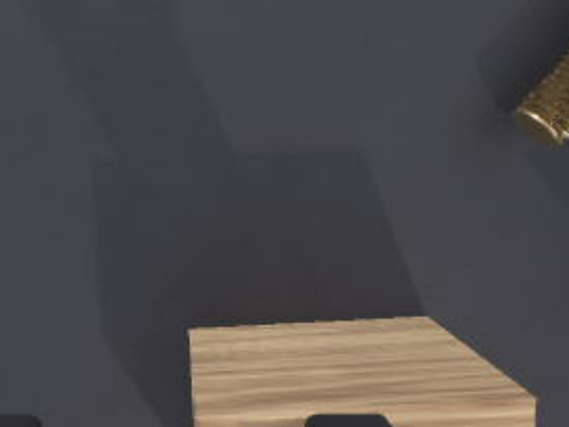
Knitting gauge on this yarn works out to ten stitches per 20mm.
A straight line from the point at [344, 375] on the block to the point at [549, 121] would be 67mm long.
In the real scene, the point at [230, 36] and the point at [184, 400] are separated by 86mm, point to point.
